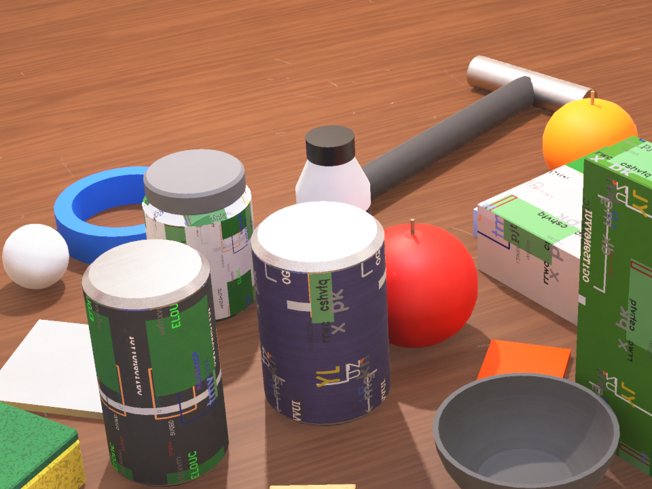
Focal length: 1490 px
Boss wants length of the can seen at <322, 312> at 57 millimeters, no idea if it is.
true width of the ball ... 42 millimeters.
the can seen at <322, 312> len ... 126 millimeters.
